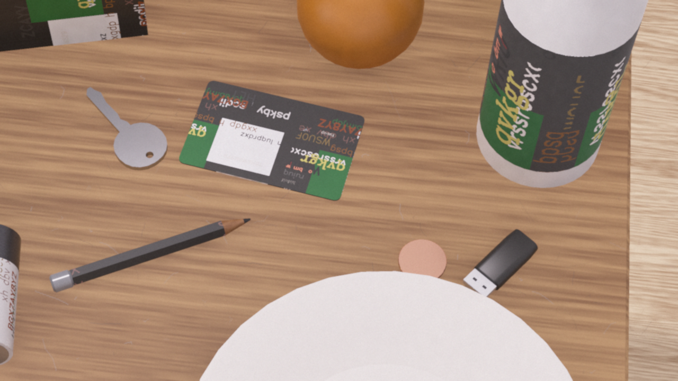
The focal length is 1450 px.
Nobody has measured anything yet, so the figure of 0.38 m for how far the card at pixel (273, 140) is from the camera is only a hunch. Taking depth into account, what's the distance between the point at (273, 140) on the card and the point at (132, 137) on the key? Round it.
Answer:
0.07 m
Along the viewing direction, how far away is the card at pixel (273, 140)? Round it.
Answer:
0.75 m
